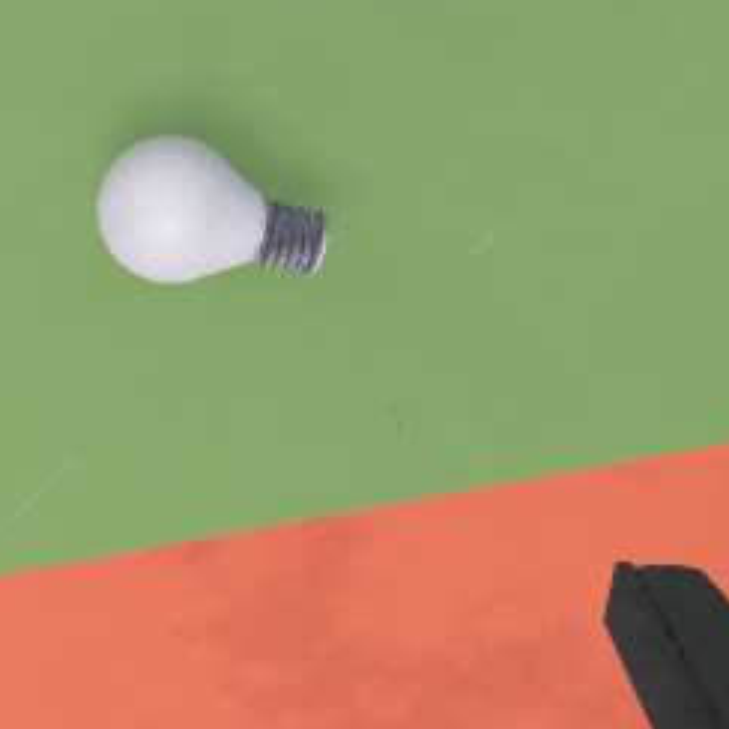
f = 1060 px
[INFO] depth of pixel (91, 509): 26.2 centimetres
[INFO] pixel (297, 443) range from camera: 26.1 centimetres
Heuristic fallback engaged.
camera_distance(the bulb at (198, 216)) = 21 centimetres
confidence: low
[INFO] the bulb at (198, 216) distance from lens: 19.7 centimetres
